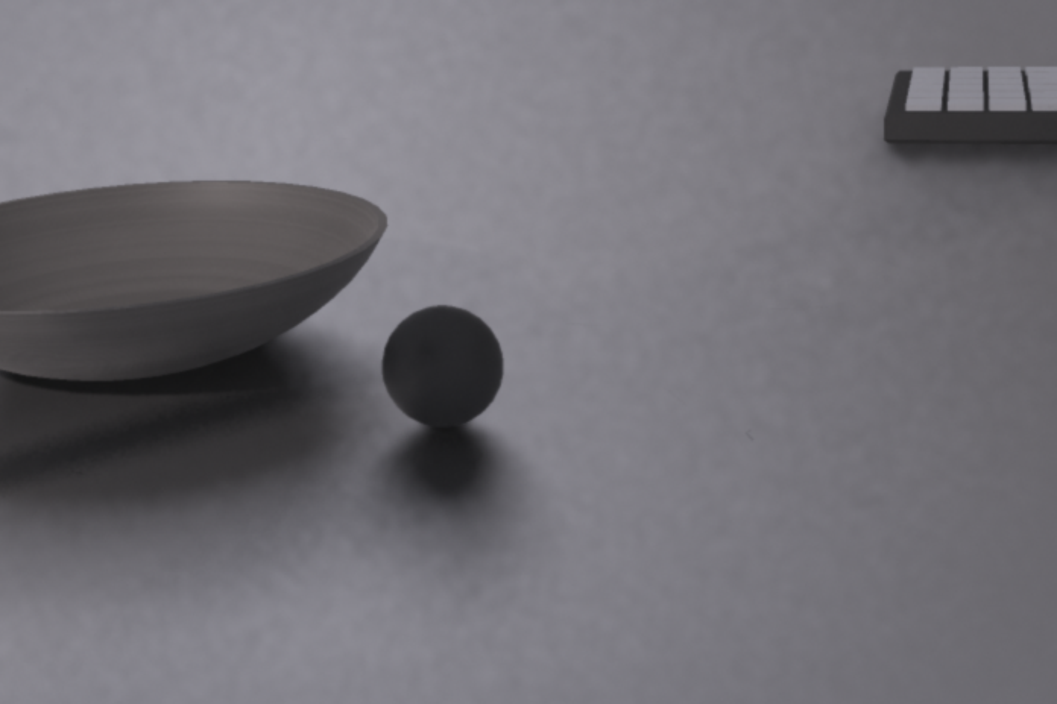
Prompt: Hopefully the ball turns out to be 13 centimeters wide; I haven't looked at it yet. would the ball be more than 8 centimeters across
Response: no

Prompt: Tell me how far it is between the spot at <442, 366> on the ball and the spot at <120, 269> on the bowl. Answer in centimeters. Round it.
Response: 20 centimeters

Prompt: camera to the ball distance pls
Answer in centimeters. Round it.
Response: 44 centimeters

